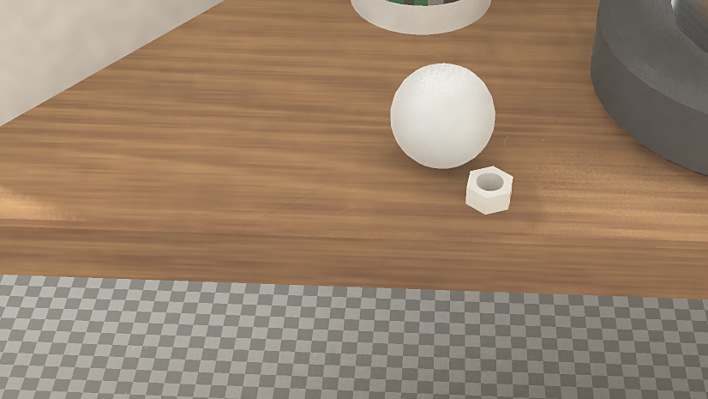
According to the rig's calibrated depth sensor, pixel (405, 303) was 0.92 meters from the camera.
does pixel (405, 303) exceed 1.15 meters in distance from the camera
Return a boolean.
false

